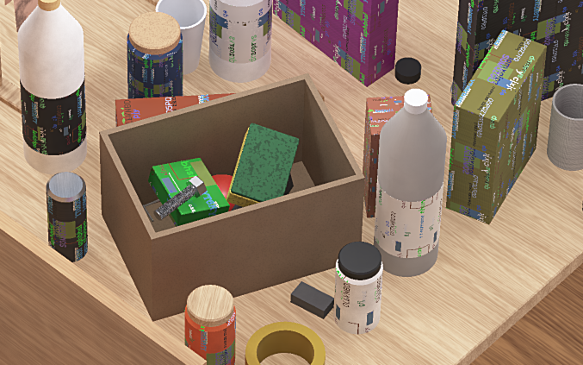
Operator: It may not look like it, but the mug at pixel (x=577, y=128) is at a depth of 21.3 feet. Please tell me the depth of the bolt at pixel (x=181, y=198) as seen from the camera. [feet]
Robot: About 20.6 feet.
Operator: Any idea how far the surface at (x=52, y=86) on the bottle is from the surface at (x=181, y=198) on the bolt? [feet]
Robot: About 1 foot.
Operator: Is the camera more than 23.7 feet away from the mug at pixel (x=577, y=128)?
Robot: No.
